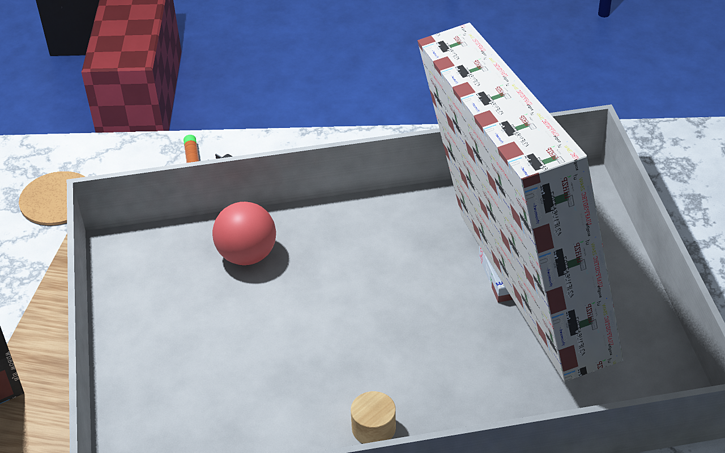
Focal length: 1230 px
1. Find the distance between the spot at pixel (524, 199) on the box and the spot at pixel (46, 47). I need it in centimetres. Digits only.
221
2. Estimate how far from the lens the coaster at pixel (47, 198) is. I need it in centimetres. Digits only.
138
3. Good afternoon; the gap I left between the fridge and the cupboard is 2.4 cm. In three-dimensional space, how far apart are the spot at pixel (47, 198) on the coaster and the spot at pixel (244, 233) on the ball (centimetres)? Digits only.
27
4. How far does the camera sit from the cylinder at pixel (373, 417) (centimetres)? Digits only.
112
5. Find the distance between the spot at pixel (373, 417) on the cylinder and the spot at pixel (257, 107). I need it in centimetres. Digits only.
173
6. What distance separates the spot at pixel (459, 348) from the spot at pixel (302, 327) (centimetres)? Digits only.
16
